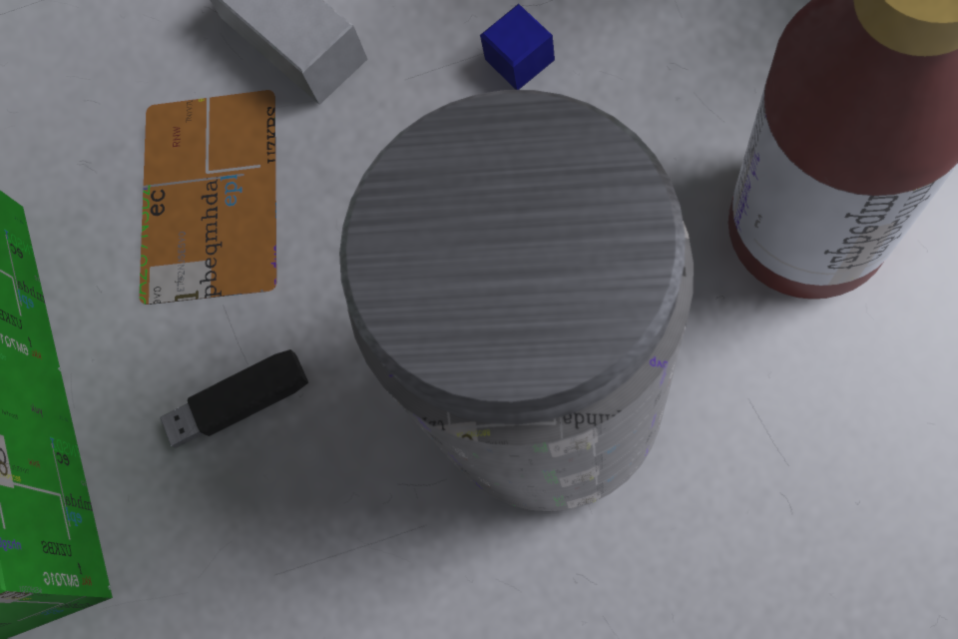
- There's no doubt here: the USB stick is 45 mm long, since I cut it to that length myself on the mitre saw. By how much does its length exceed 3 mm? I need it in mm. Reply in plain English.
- Going by the figure you gave, it's 42 mm.
